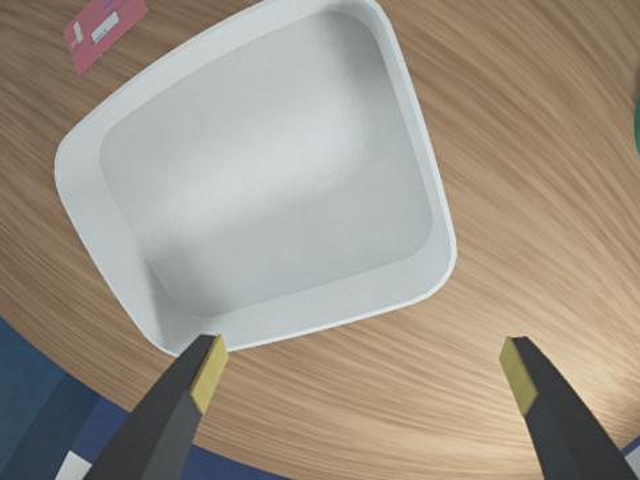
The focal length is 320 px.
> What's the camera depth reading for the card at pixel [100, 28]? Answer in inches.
7.1 inches
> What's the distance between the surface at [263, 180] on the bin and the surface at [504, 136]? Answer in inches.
6.9 inches
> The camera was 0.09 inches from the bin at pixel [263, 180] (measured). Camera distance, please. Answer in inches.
That 0.09 inches doesn't fit this picture. I'd estimate 8.8 inches.
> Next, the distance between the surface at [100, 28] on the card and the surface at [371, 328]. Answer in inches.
13.6 inches
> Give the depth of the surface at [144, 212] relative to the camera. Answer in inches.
9.6 inches
